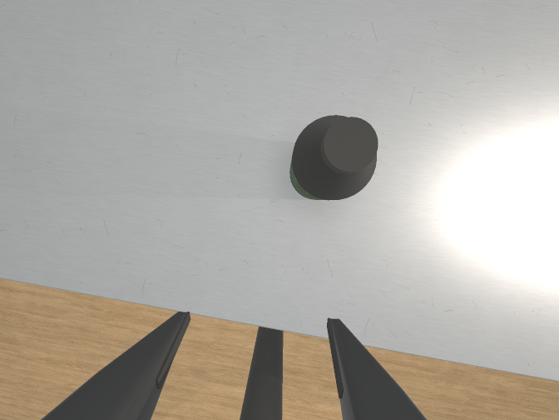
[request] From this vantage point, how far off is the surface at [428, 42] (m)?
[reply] Estimated at 0.31 meters.
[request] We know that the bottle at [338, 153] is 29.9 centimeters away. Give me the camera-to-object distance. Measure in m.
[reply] The depth is 0.299 meters.
